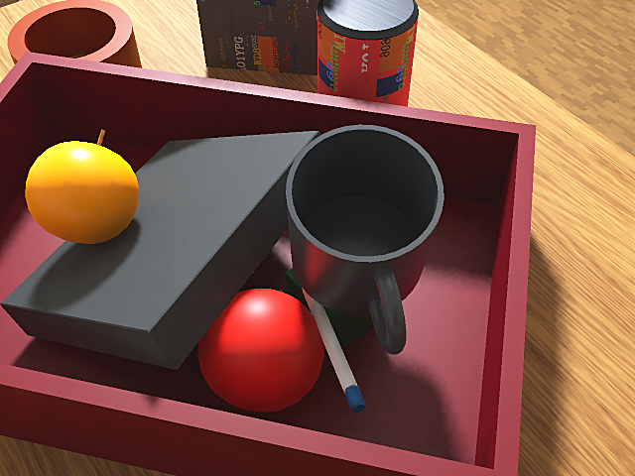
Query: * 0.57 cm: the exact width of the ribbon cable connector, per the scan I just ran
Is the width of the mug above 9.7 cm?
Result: no
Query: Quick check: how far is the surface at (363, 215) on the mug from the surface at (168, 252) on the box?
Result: 12.1 cm
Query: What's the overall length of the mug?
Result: 10.9 cm
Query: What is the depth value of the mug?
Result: 44.3 cm
